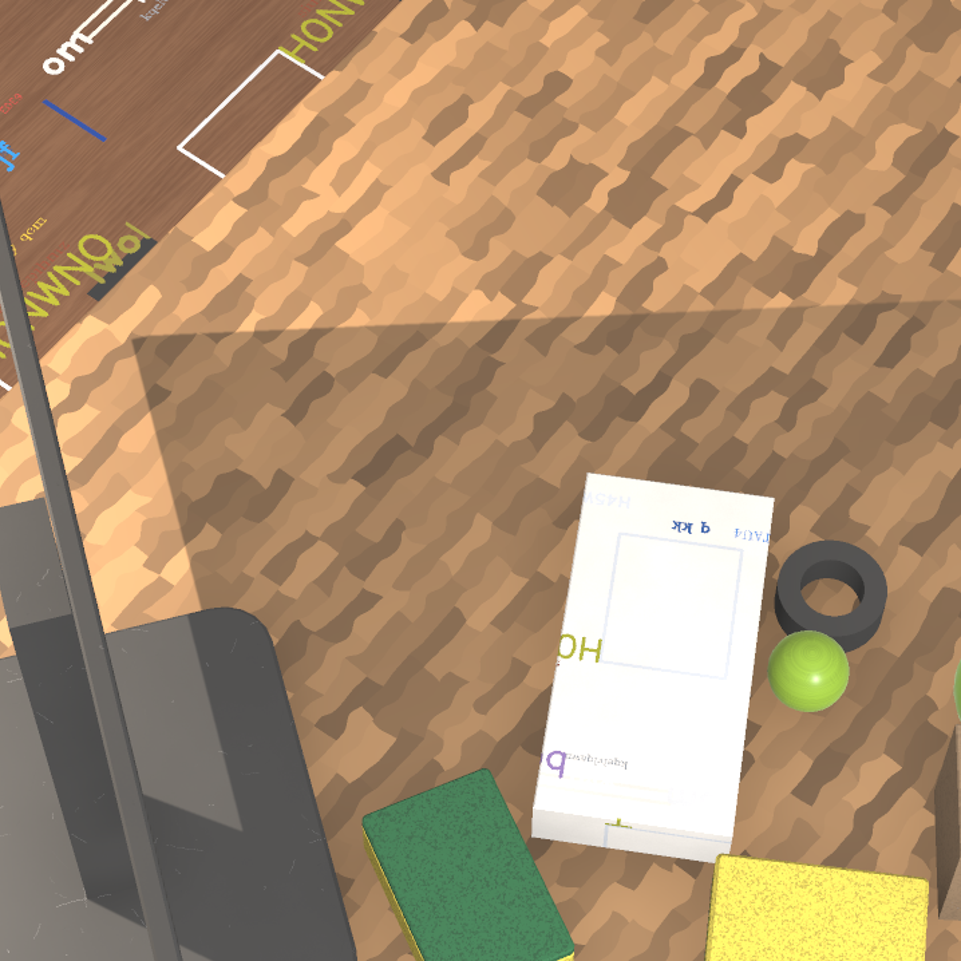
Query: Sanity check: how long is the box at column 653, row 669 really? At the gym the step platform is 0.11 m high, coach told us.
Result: ~0.19 m
